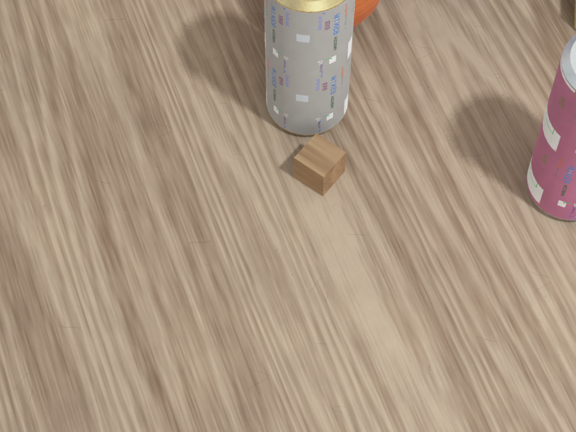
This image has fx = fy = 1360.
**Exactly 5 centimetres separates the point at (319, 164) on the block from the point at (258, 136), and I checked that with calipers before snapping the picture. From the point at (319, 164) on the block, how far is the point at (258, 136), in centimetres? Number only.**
5

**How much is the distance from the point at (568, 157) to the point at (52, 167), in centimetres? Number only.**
28

